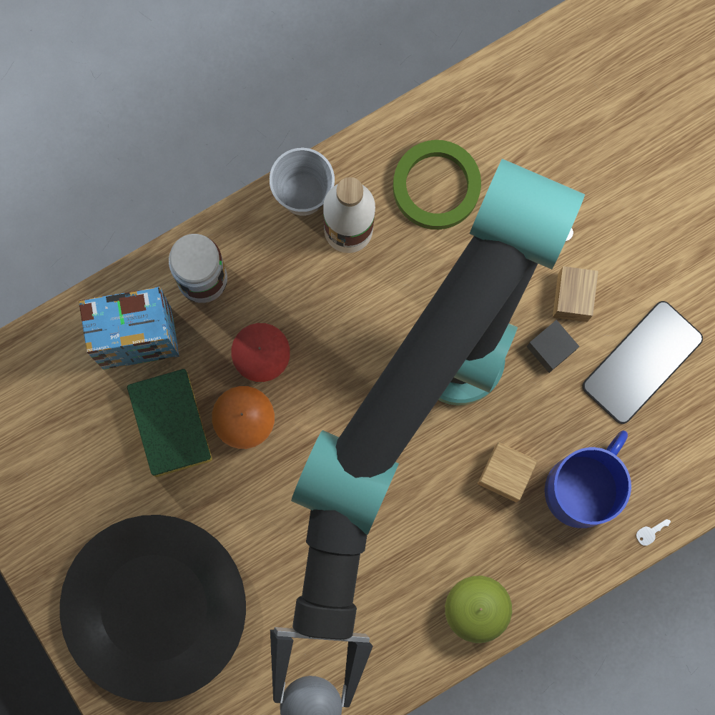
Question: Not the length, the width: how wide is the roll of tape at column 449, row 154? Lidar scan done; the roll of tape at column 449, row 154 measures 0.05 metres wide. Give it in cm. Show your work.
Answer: Physical size ≈ 5.0 cm (from the question)
No estimate is needed, so the answer is 5.0 cm.
